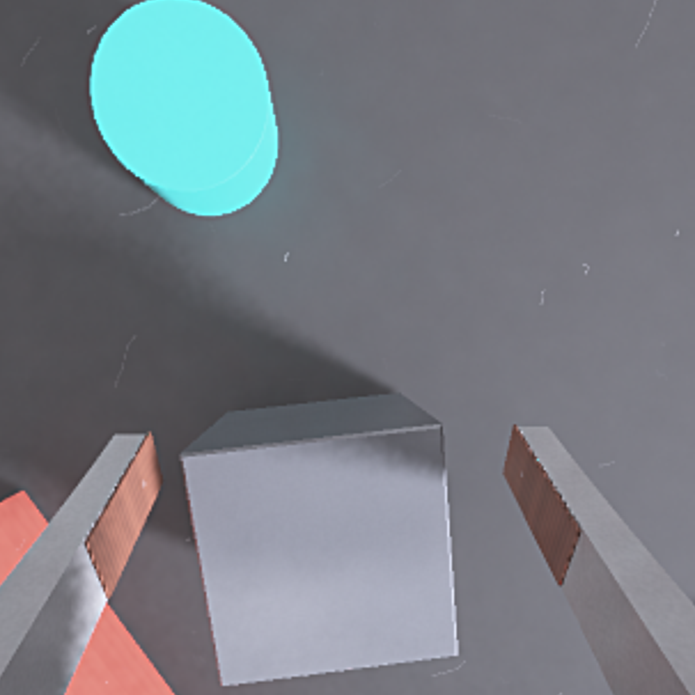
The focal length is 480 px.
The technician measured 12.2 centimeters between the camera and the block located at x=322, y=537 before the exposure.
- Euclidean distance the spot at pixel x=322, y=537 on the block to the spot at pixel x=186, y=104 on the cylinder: 13.3 centimeters
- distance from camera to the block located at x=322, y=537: 12.2 centimeters
